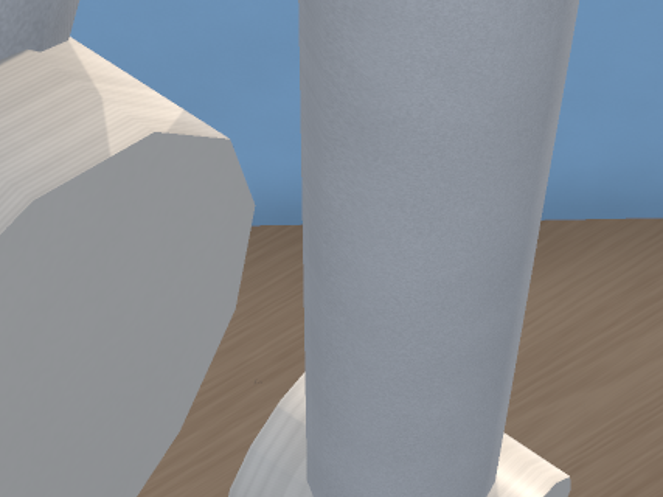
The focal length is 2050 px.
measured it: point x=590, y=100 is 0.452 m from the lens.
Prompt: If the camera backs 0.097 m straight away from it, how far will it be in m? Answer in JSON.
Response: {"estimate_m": 0.549}

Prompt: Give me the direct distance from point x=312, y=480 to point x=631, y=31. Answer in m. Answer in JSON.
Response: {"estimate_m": 0.139}

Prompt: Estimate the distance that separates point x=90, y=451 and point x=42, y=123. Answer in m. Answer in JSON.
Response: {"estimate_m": 0.026}

